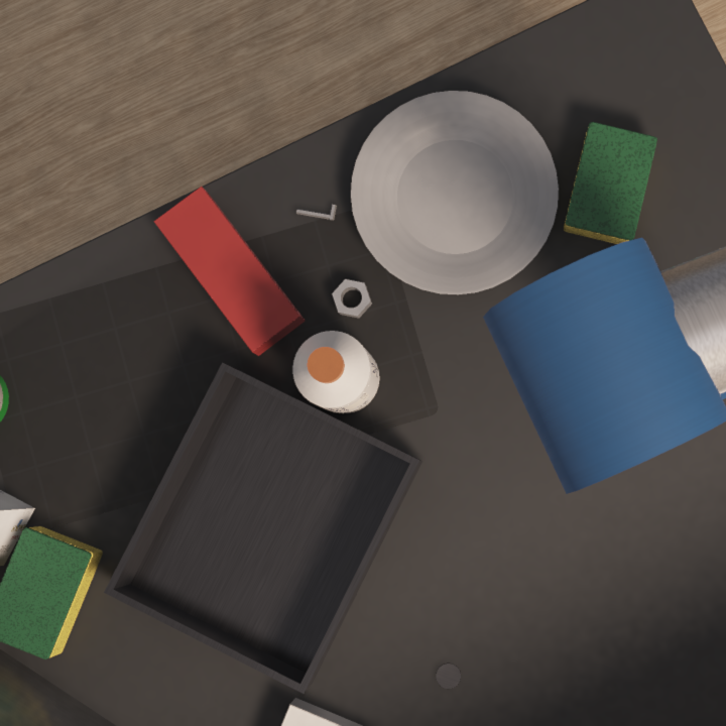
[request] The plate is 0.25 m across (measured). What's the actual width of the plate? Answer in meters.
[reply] 0.25
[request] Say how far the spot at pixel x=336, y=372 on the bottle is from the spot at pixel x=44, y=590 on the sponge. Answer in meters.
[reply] 0.449
